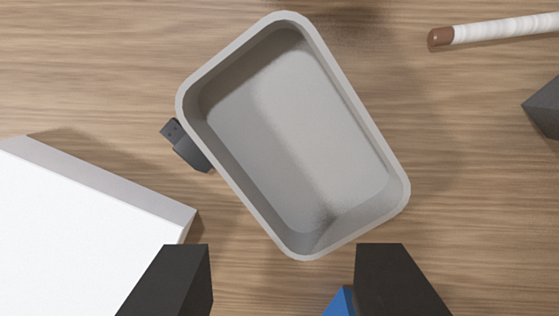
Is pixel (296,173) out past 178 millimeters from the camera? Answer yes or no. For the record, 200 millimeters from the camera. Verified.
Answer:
yes
